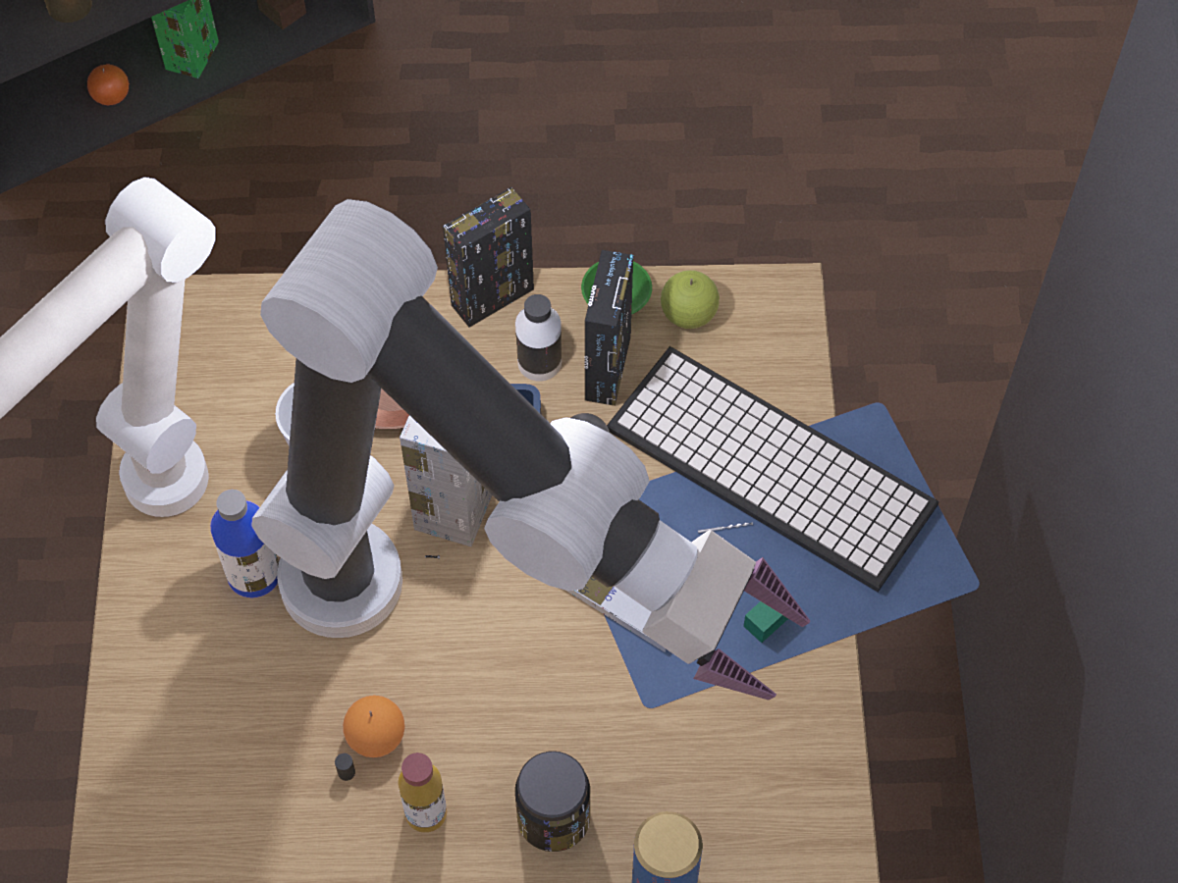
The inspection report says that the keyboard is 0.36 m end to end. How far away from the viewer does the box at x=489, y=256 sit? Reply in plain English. It's 2.36 m away.
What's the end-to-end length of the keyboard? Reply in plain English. I'll go with the given 0.36 m.
